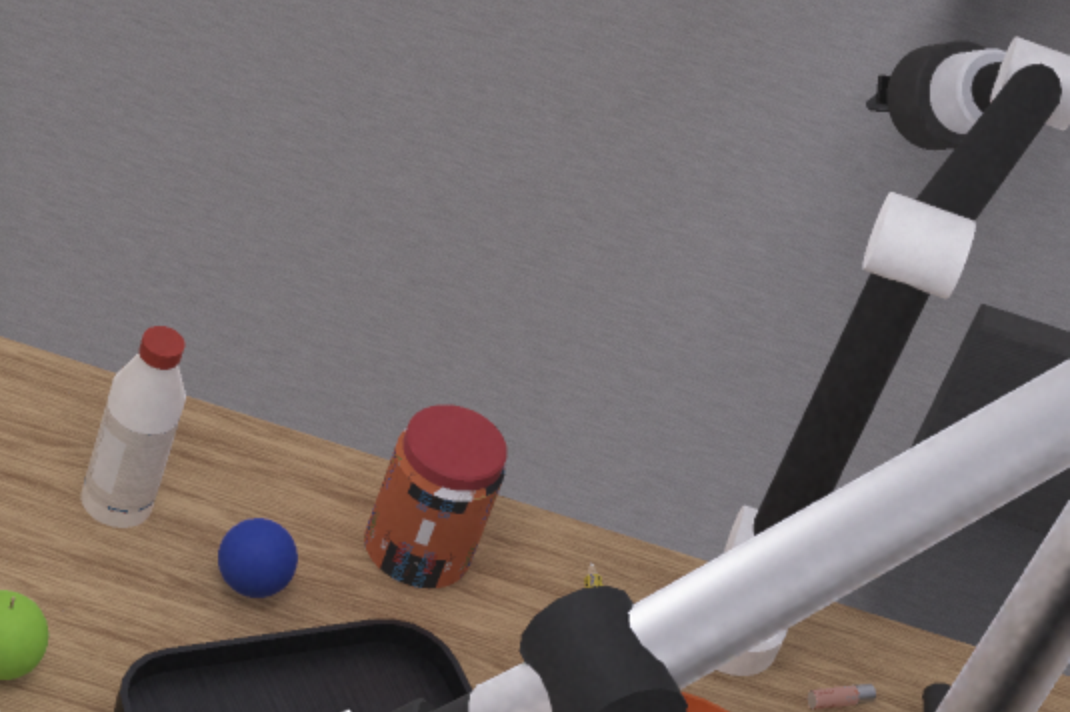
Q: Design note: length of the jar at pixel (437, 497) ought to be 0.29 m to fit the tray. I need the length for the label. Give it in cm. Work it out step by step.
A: Distance ≈ 287.9 cm
Endpoints: (404, 583), (468, 411)
Size in pixels = √((468 - 404)² + (583 - 411)²) = 184 px
Focal length ≈ 4020 px
Real size = distance · size in pixels / focal length = 287.9 · 184 / 4020 = 13.2 cm
